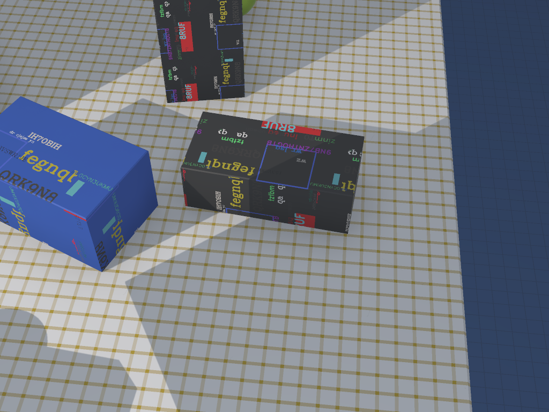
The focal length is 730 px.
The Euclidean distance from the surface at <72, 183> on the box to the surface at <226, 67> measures 19.4 cm.
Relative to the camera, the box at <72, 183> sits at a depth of 52.5 cm.
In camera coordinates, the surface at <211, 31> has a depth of 61.9 cm.
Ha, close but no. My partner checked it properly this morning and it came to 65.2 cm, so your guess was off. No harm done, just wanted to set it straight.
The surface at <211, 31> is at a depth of 65.2 cm.
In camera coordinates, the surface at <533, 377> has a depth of 130.4 cm.
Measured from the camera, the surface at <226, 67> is 68.6 cm away.
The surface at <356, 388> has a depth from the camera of 52.5 cm.
